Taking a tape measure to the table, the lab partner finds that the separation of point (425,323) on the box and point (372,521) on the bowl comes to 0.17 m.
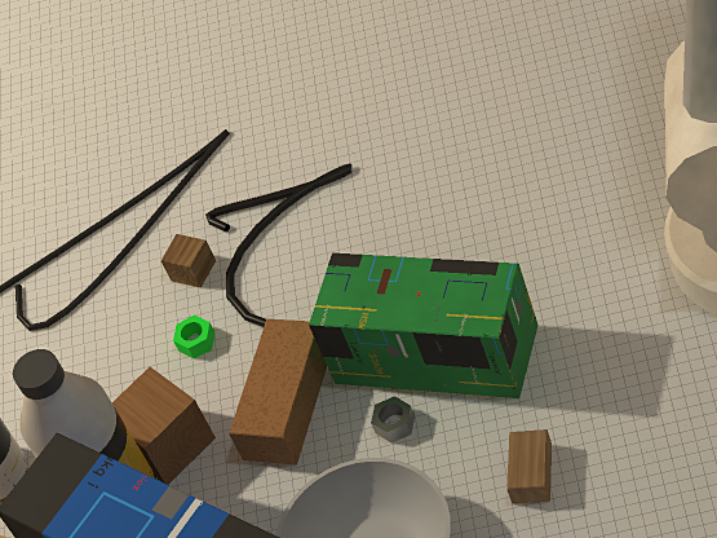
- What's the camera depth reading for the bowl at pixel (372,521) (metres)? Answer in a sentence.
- The distance from the camera to the bowl at pixel (372,521) is 1.8 m.
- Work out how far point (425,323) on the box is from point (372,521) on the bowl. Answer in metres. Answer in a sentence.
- The vector from point (425,323) on the box to point (372,521) on the bowl has a length of 0.17 m.
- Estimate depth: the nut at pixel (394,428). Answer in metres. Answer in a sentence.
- In camera coordinates, the nut at pixel (394,428) has a depth of 1.84 m.
